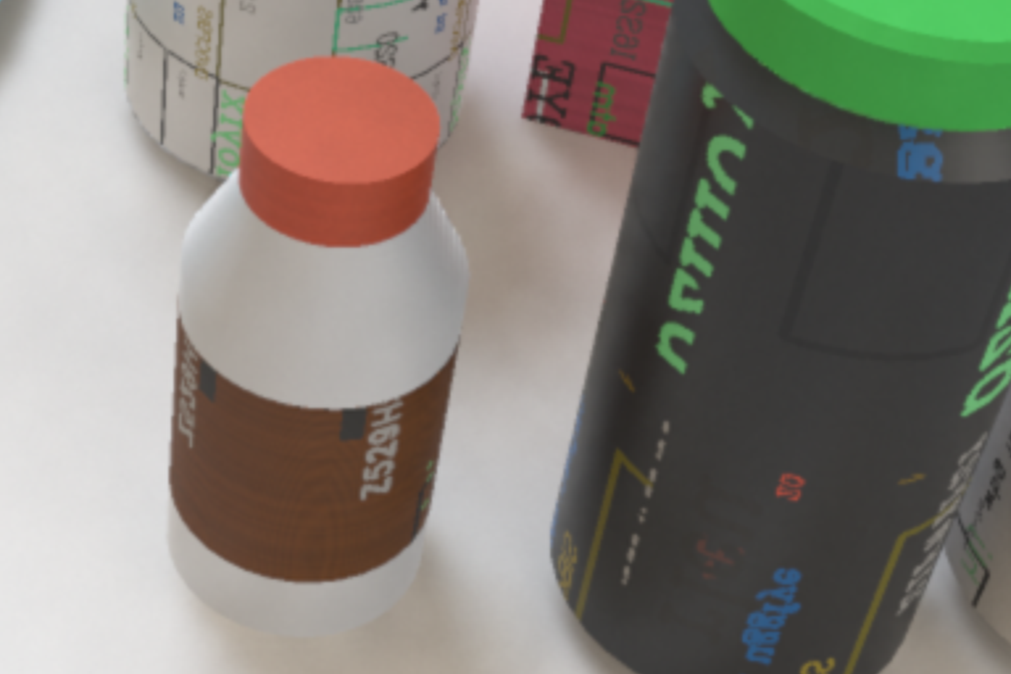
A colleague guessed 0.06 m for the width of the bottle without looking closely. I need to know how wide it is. 0.045 m
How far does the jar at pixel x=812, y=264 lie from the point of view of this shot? 0.32 m
